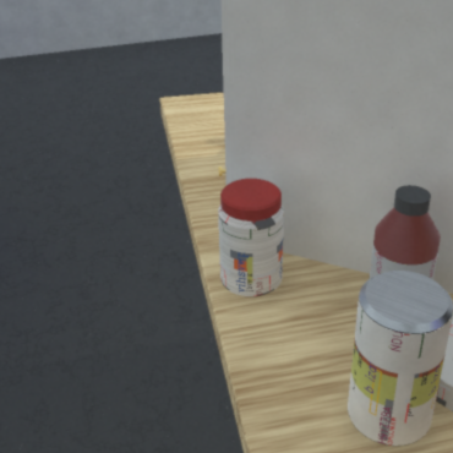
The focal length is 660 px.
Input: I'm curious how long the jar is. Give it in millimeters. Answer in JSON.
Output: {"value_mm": 114}
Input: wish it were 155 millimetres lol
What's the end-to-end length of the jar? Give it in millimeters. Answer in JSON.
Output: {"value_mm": 114}
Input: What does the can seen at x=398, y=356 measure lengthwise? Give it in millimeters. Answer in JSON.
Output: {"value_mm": 132}
